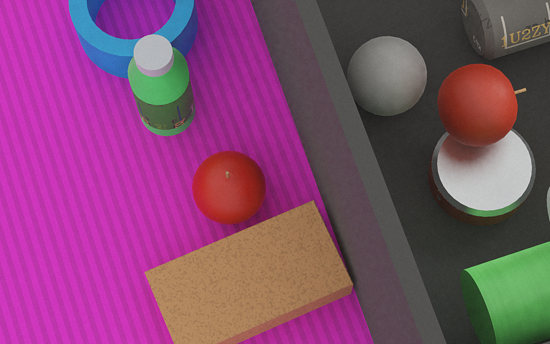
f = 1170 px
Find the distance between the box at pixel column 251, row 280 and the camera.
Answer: Roughly 92.5 centimetres.
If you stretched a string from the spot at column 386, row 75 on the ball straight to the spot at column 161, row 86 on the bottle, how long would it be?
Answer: Close to 18.3 centimetres.
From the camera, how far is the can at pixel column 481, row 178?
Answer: About 94.9 centimetres.
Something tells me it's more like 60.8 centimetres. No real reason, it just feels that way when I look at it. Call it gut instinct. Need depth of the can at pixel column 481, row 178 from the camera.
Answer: 94.9 centimetres from the camera.
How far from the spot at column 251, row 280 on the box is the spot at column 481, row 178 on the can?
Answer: ~20.5 centimetres
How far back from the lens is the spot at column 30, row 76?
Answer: Around 102.2 centimetres.
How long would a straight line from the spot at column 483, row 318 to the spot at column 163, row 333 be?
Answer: The distance is about 25.9 centimetres.
